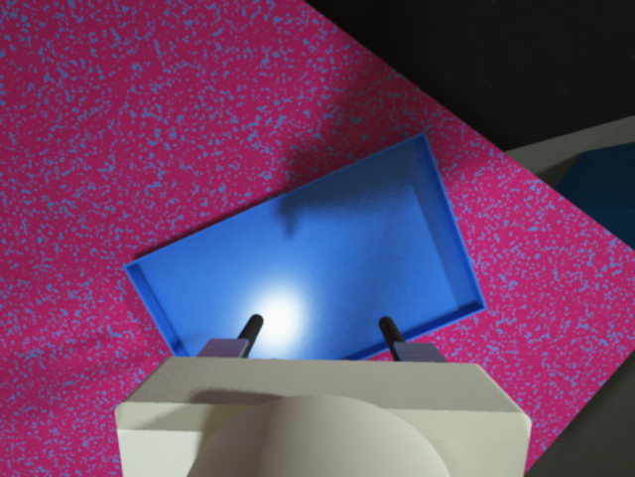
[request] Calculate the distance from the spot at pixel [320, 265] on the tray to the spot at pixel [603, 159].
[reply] 134 centimetres
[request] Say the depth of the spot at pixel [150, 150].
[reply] 22.1 centimetres
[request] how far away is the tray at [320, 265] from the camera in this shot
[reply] 23.6 centimetres
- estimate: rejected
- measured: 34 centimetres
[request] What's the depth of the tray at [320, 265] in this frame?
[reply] 34 centimetres
